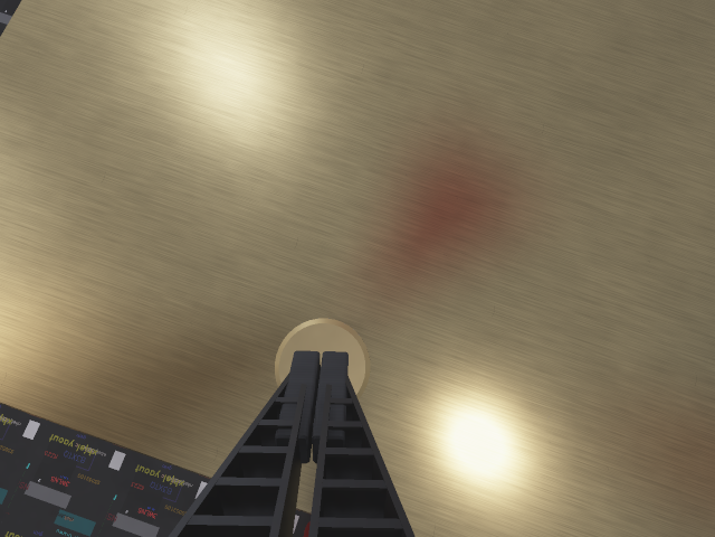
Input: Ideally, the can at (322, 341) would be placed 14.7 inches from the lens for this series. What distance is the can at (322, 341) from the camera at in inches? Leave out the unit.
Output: 10.8
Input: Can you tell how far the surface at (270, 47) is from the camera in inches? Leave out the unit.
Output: 17.2
